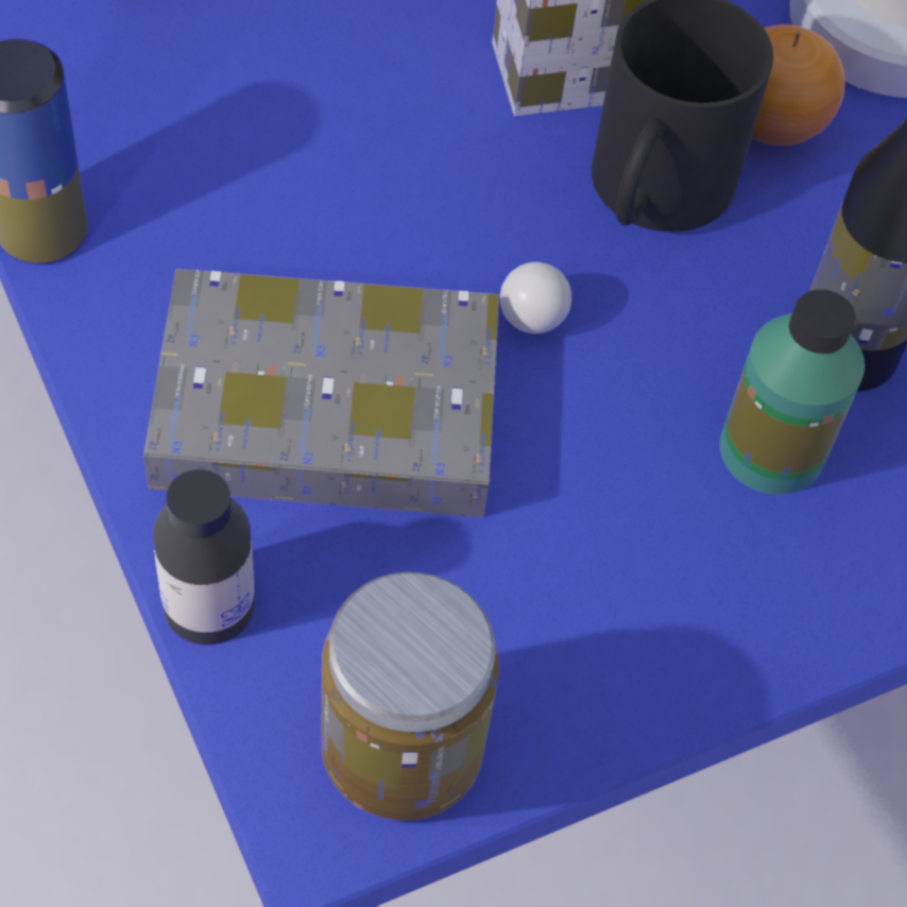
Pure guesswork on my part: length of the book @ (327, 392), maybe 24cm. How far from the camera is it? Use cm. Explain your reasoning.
True size: about 17.9 cm
Endpoints: (157, 378), (492, 406)
Size in the image = sqrt((492 - 157)^2 + (406 - 378)^2) = 336 px
Focal length: about 1860 px
Depth = focal length * true size / size in the image = 1860 * 17.9 / 336 = 99.1 cm
